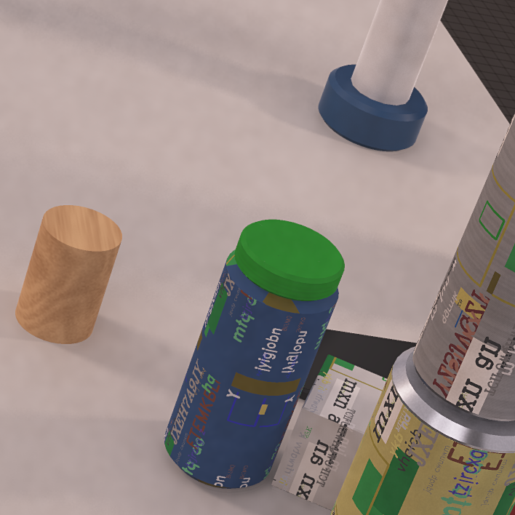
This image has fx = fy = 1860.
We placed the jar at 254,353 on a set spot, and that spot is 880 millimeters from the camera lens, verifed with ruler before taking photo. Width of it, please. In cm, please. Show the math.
Depth = 88.0 cm, as given
Edges: (200, 334), (307, 375)
Size in the image = sqrt((307 - 200)^2 + (375 - 334)^2) = 115 px
Actual size = depth * size in the image / focal length = 88.0 * 115 / 1860 = 5.4 cm
